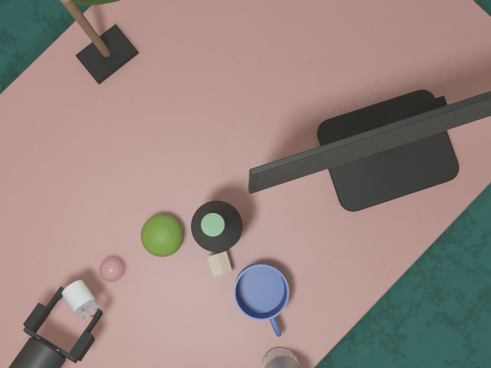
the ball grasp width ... 4.1 cm
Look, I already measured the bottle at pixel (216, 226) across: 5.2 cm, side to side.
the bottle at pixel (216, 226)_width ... 5.2 cm
